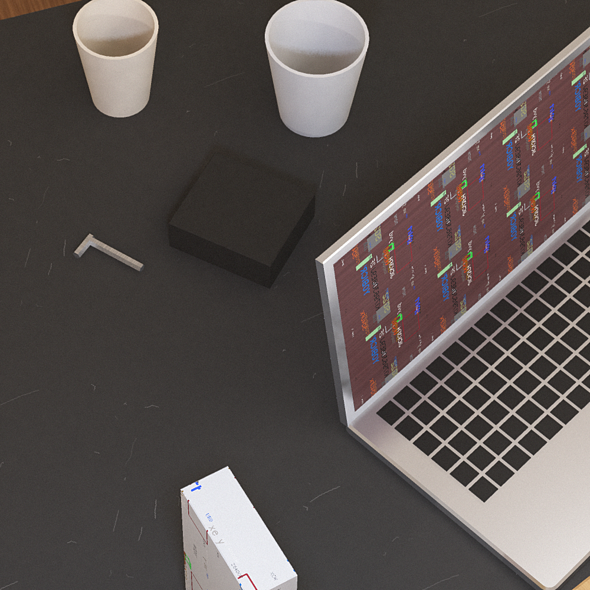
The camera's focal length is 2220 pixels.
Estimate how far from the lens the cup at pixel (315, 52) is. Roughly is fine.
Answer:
The distance from the camera to the cup at pixel (315, 52) is 1.9 m.
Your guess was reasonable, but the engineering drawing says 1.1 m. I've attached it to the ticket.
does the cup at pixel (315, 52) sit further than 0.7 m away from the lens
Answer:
yes
